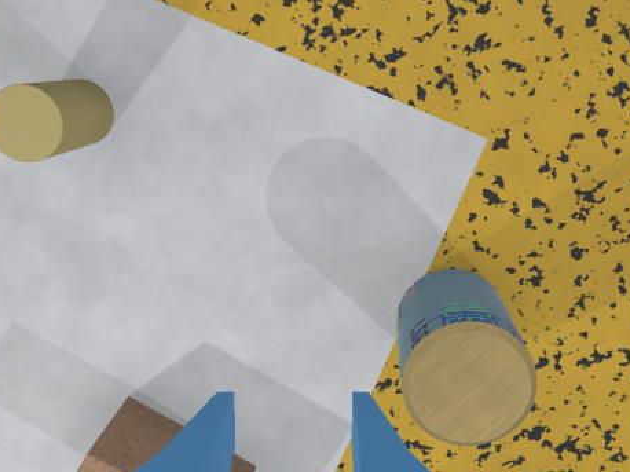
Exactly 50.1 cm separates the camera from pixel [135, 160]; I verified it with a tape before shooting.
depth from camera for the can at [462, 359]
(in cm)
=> 40
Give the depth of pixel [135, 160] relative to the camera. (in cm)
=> 50.1
